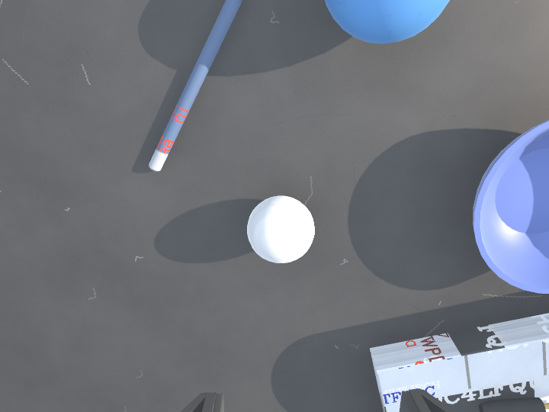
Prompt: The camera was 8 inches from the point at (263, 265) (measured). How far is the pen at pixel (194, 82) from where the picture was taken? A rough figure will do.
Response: Depth: 7 inches.

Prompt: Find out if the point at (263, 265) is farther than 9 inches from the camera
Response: no

